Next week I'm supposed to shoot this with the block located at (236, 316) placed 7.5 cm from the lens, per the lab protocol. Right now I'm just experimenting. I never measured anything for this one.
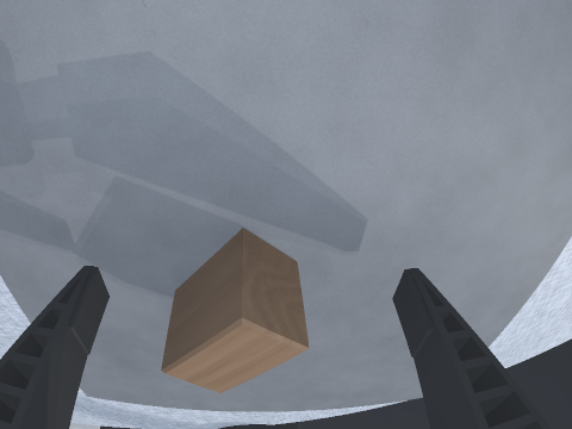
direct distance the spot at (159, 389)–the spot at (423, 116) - 22.5 cm
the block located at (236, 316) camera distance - 9.3 cm
